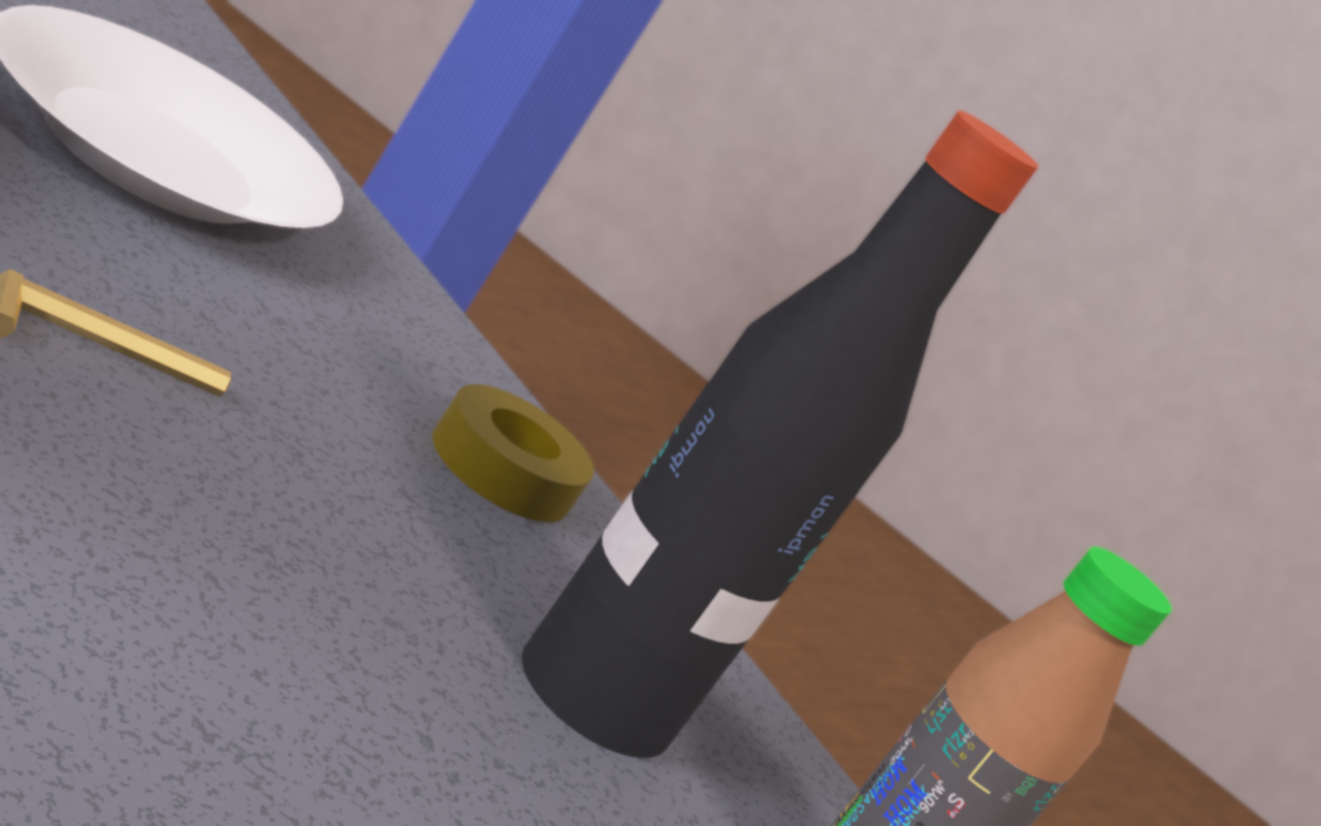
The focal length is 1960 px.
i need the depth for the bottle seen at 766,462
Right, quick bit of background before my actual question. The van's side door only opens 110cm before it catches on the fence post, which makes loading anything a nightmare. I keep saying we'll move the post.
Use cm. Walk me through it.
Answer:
Real size ≈ 5.9 cm
Edges: (712, 375), (862, 487)
Size in pixels = √((862 - 712)² + (487 - 375)²) = 187 px
Distance from the camera = focal length × real size / size in pixels = 1960 × 5.9 / 187 = 61.8 cm
